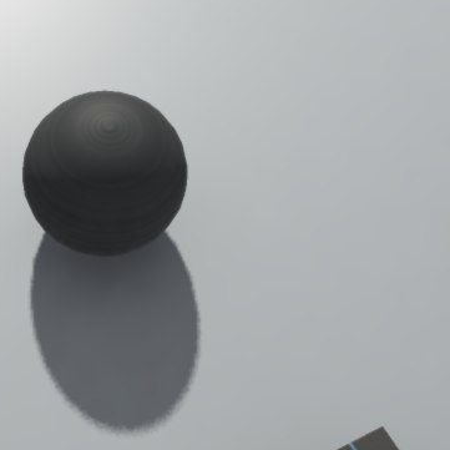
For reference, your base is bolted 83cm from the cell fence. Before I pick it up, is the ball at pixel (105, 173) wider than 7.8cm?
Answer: Nope
